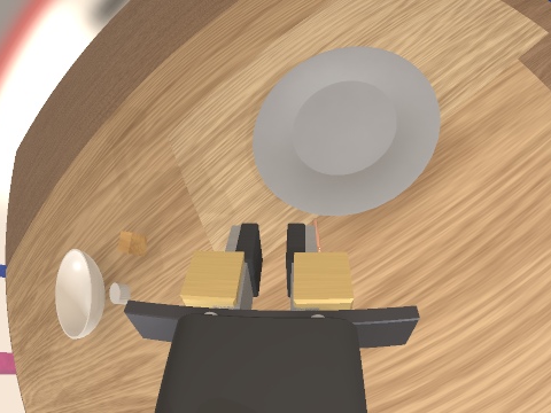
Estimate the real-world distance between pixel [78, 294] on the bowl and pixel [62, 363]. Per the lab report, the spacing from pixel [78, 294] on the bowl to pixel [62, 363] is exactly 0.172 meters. 0.172 meters
